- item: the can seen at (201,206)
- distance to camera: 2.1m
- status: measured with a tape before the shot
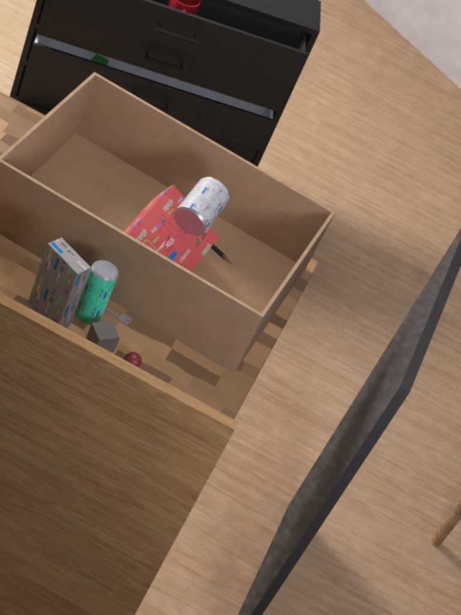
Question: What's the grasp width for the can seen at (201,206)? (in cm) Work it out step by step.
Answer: Depth = 210.0 cm, as given
Edges: (188, 195), (215, 217)
Size in pixels = √((215 - 188)² + (217 - 195)²) = 35 px
Focal length ≈ 1370 px
Actual size = depth · size in pixels / focal length = 210.0 · 35 / 1370 = 5.4 cm
